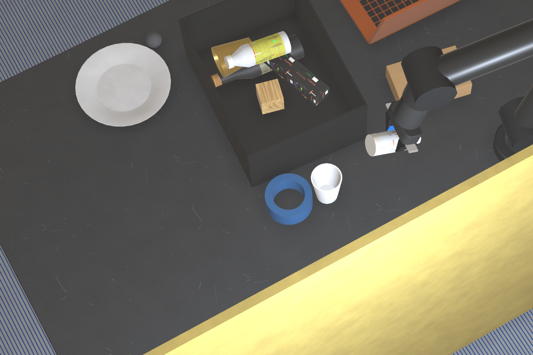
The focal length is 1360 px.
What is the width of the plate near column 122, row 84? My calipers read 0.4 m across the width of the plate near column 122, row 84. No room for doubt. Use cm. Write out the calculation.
Physical span = 40.0 cm (your figure)
Answer: 40.0 cm
